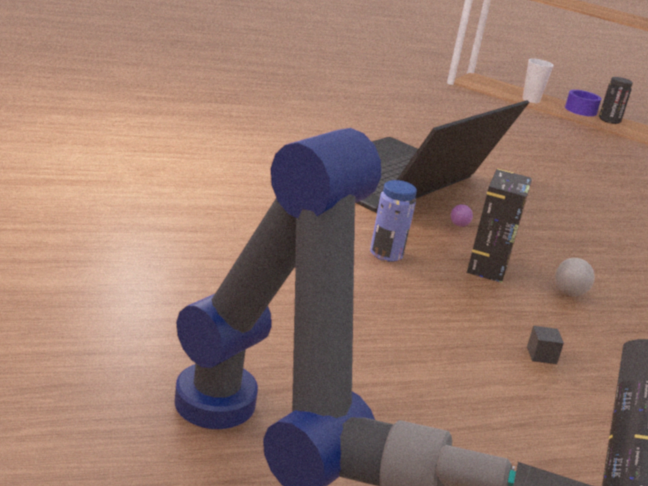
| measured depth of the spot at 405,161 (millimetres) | 1920 |
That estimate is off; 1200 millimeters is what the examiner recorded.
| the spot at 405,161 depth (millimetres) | 1200 |
